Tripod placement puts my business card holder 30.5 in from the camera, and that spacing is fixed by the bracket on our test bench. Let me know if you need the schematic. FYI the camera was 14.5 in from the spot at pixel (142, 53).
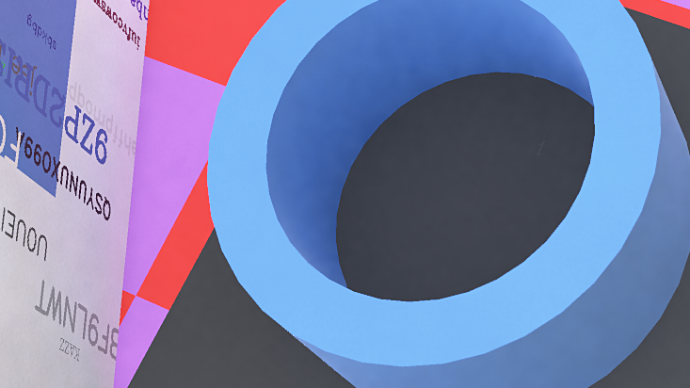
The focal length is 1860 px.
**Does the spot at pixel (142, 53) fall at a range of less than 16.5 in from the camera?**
yes

